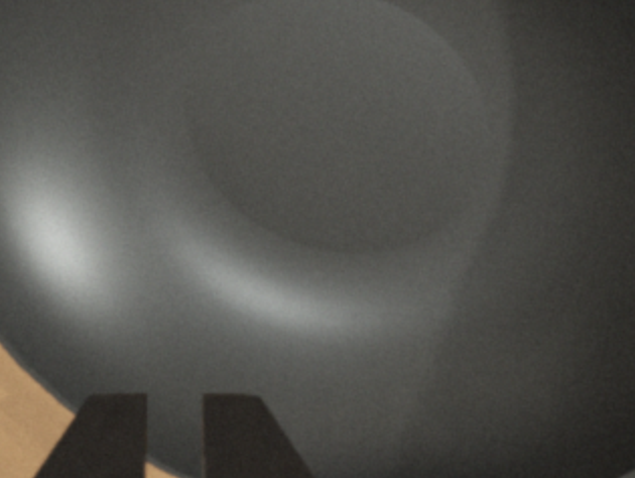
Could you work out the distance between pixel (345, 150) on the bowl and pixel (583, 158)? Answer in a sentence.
From pixel (345, 150) on the bowl to pixel (583, 158) it is 2.2 inches.
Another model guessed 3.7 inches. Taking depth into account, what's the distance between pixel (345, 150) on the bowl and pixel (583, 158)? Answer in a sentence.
Between pixel (345, 150) on the bowl and pixel (583, 158), the distance is 2.2 inches.
